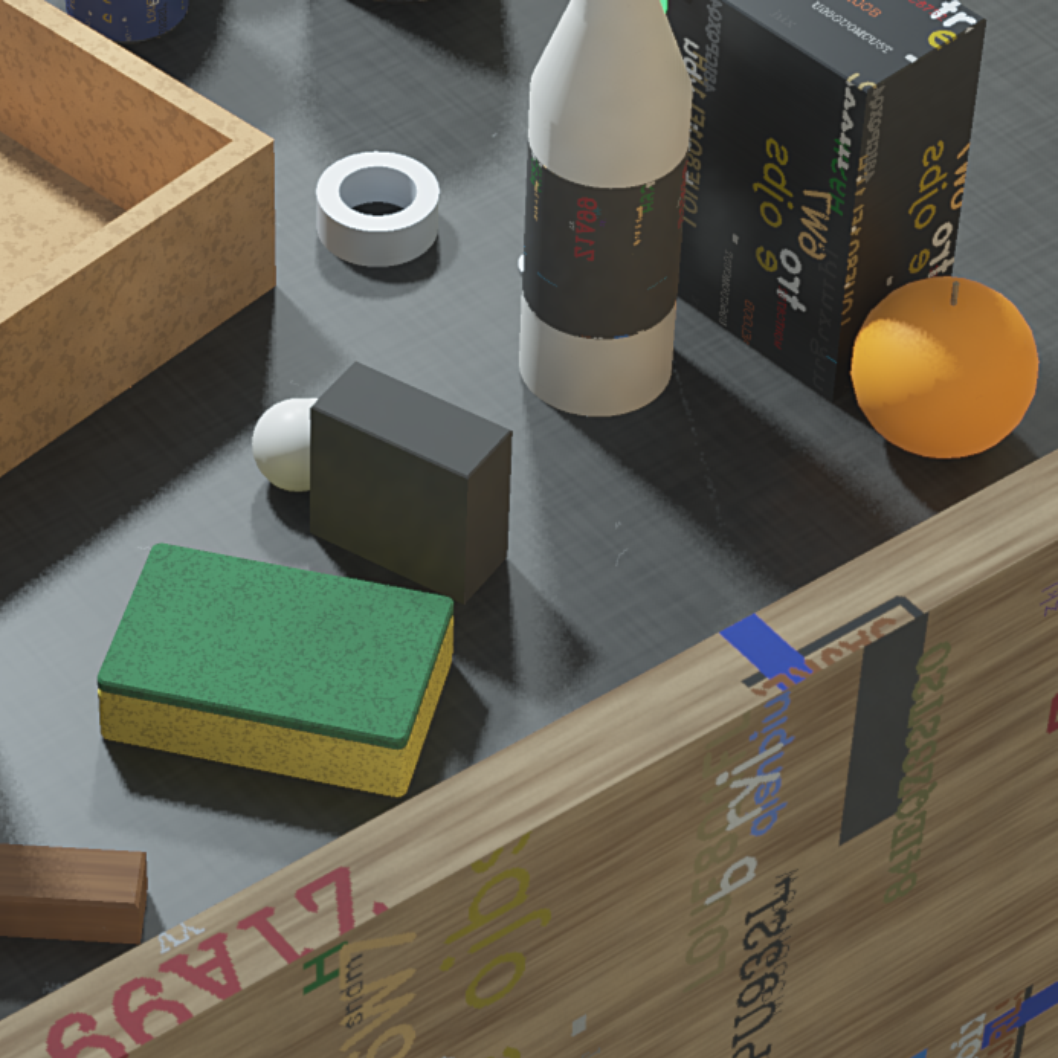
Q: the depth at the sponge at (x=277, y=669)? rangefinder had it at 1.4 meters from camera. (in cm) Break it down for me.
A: Depth ≈ 140.0 cm (given)
So the depth is 140.0 cm.
